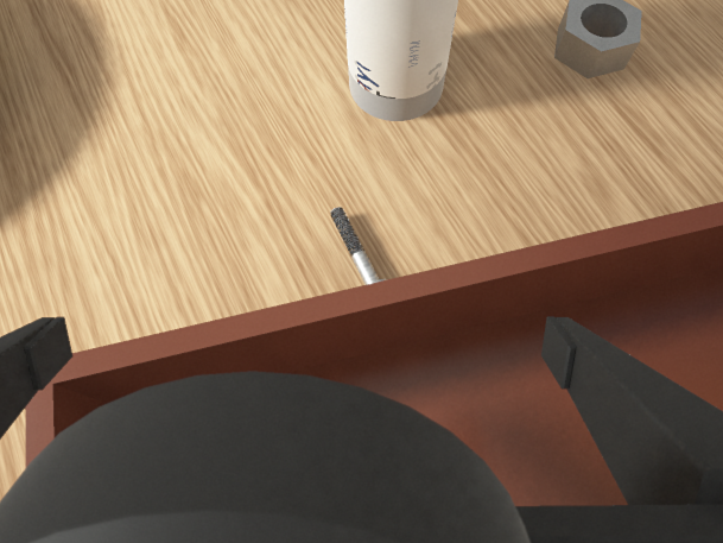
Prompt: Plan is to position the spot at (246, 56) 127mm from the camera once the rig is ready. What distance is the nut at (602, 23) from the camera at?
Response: 256mm

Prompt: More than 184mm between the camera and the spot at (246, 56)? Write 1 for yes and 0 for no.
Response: 1

